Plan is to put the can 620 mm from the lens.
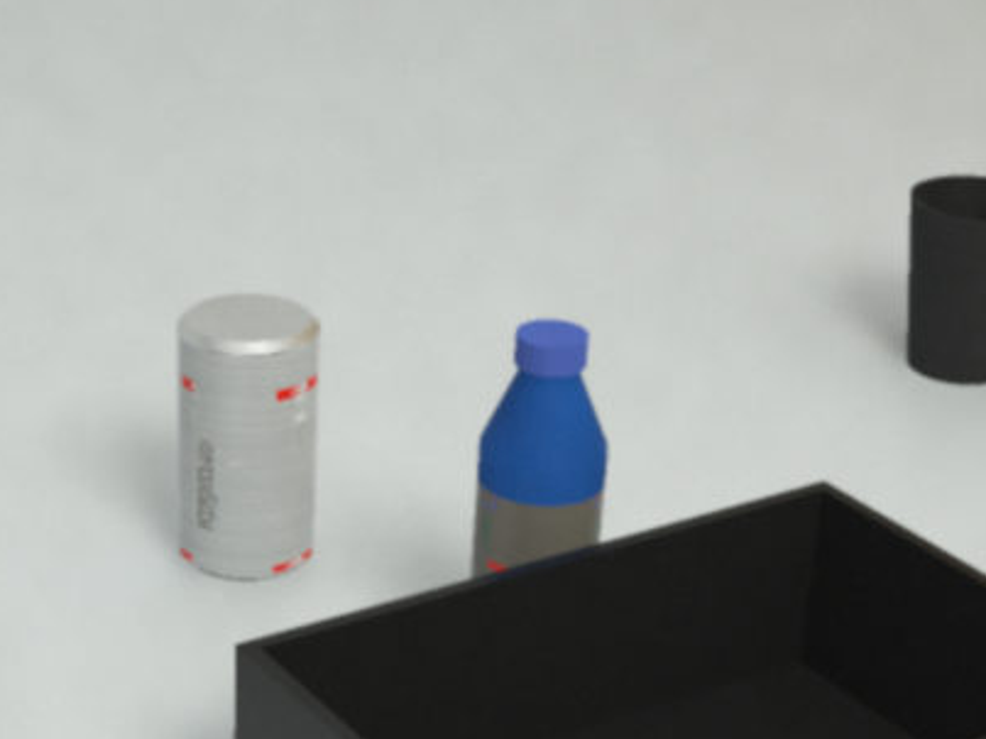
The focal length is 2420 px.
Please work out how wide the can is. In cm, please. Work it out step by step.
Distance from the camera ≈ 111.7 cm
Endpoints: (177, 436), (316, 436)
Size in the image = 316 - 177 = 139 px
True size = distance from the camera × size in the image / focal length = 111.7 × 139 / 2420 = 6.4 cm
